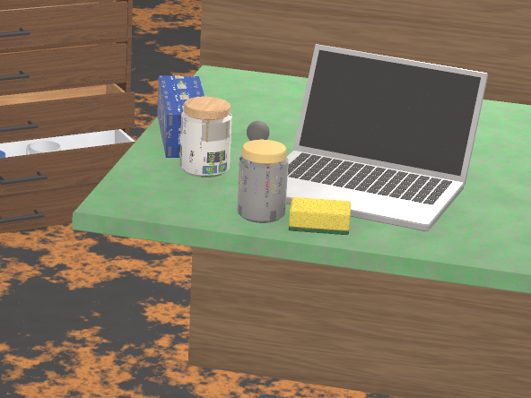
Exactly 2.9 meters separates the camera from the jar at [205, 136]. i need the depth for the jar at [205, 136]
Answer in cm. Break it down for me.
Distance ~ 290.0 cm (as stated)
There's nothing to calculate: the depth is 290.0 cm.
